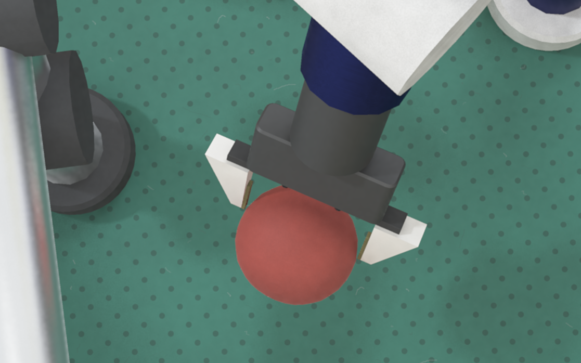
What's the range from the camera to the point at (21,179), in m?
around 0.695 m
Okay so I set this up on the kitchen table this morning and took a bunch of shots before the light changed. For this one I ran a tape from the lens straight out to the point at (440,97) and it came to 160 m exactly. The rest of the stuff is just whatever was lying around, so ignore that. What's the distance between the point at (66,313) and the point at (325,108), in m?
around 0.401 m
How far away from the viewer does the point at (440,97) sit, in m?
I think there's been a mix-up: it looks like 0.961 m, not 160 m.
